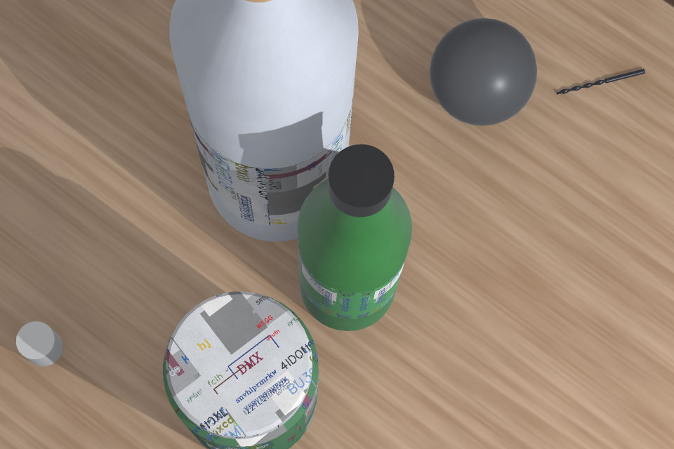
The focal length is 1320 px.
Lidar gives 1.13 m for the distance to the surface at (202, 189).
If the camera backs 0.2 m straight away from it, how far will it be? 1.33 m
